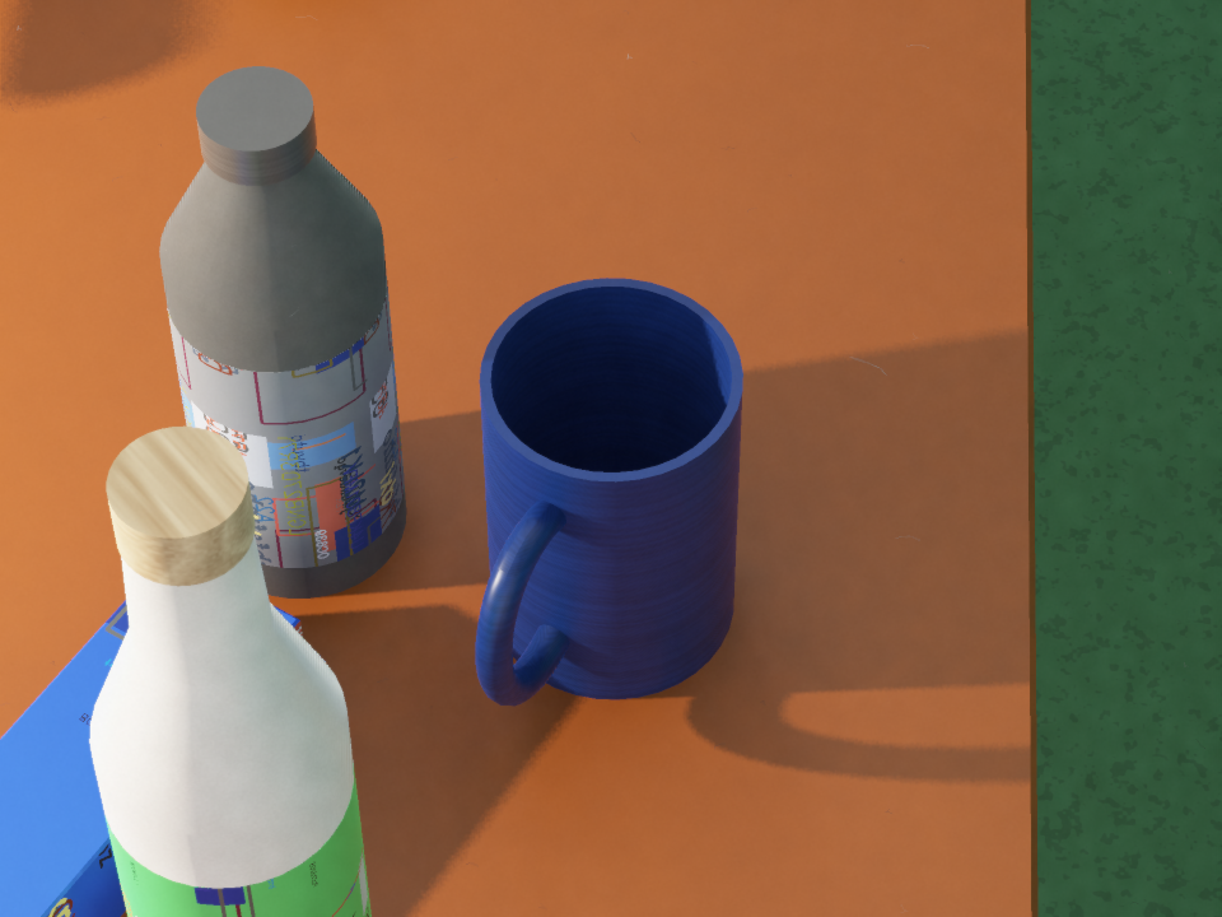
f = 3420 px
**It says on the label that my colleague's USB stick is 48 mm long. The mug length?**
Around 122 mm long.

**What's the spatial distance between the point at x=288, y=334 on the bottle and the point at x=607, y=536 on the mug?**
Estimated: 100 mm.

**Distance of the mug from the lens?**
It's 907 mm away.

